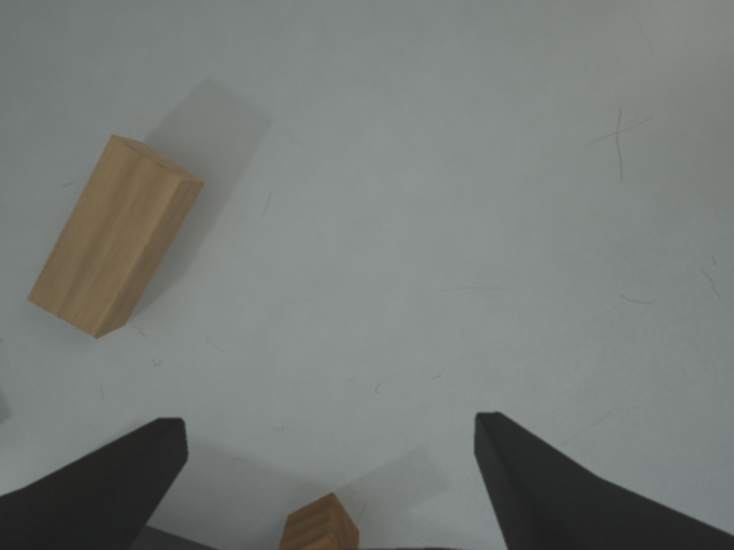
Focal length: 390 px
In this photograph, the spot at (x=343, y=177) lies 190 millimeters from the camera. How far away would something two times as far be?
380 millimeters
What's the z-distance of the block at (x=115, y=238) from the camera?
175 millimeters
